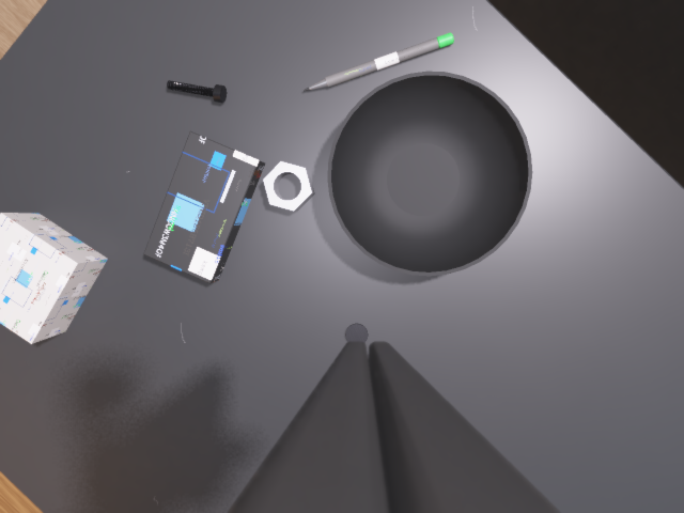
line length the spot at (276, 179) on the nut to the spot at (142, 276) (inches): 6.4
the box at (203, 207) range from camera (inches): 16.5
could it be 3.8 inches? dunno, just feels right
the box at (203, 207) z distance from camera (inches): 16.5
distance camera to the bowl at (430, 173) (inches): 16.6
